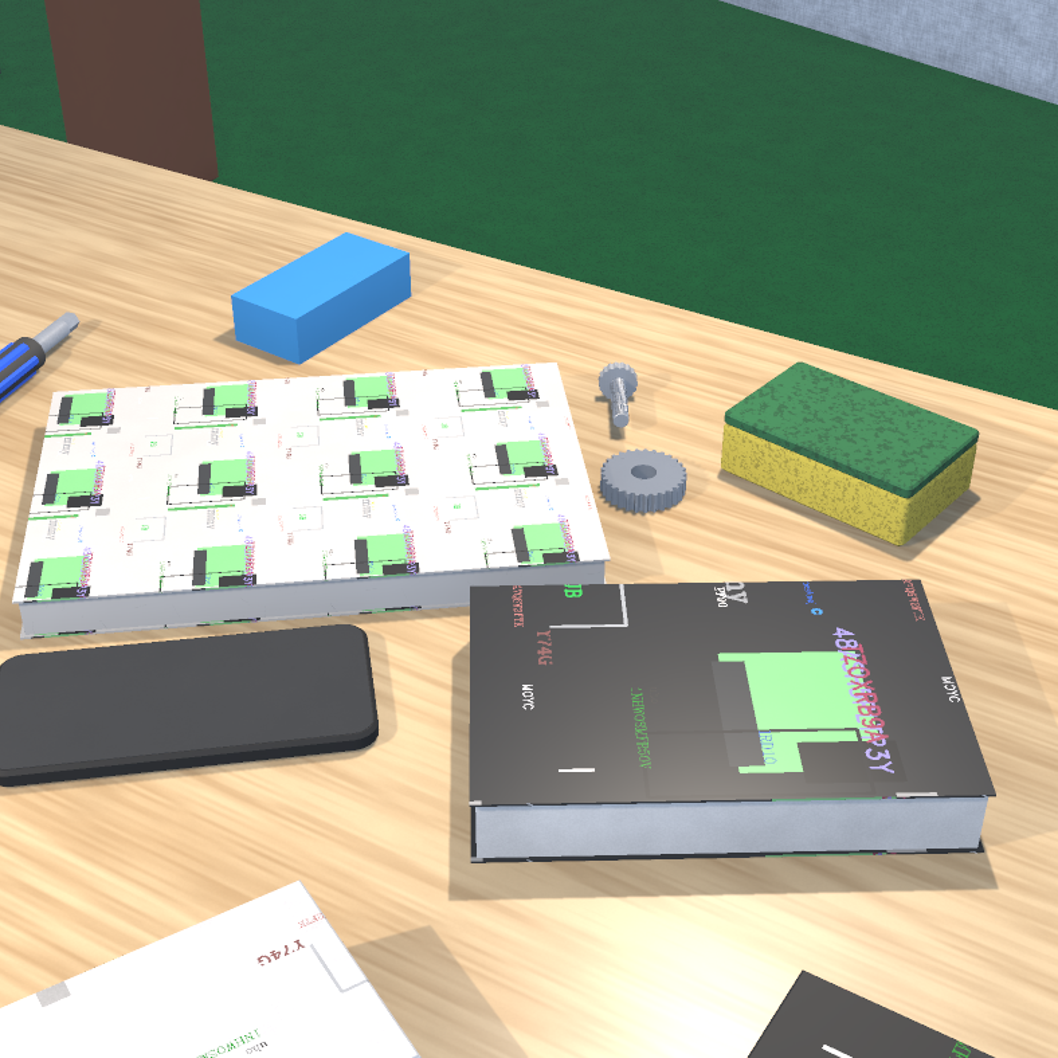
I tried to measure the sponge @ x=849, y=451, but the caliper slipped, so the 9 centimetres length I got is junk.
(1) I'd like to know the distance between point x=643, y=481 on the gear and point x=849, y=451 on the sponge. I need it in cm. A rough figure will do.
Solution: About 9 centimetres
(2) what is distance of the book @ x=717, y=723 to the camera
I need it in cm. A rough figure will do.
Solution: About 62 centimetres
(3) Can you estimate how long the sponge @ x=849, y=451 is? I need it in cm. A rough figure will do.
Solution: About 11 centimetres
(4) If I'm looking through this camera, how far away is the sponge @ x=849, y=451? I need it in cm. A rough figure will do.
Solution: About 76 centimetres
